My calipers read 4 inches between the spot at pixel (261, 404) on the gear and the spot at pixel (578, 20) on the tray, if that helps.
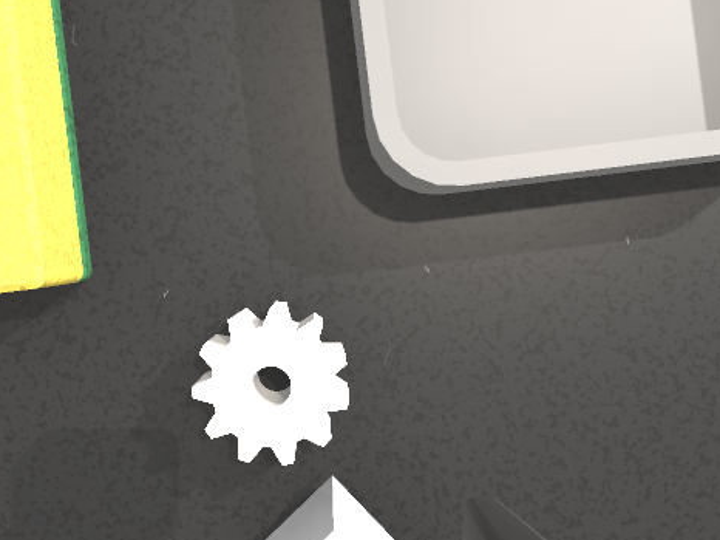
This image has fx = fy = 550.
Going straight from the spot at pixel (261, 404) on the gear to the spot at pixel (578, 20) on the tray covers 4 inches.
